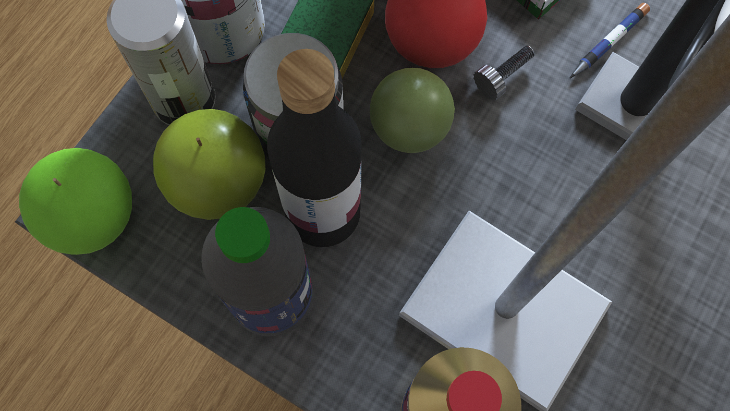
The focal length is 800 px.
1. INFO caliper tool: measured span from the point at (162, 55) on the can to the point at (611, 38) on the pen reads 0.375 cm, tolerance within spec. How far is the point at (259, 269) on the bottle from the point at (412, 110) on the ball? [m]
Roughly 0.191 meters.
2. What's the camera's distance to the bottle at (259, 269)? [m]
Roughly 0.475 meters.
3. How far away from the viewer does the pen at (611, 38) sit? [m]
Roughly 0.679 meters.
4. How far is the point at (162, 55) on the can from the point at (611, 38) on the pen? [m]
It looks closer to 0.375 meters, so I'd double-check that 0.375 cm.
